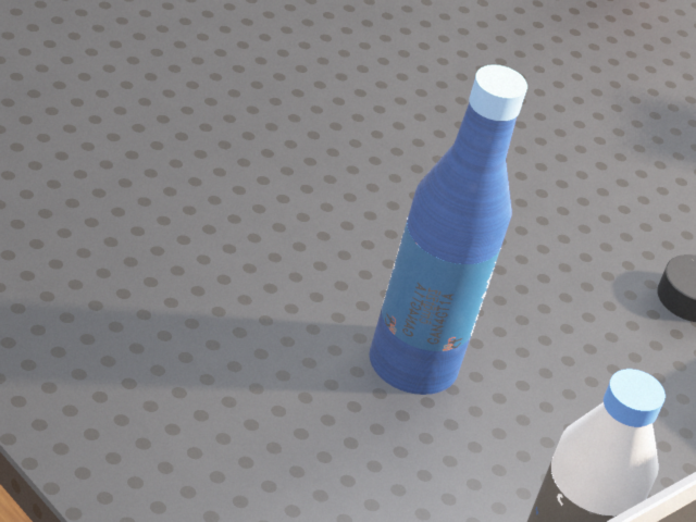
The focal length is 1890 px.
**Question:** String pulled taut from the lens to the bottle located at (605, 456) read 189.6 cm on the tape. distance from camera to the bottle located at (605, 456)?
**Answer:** 189.6 cm

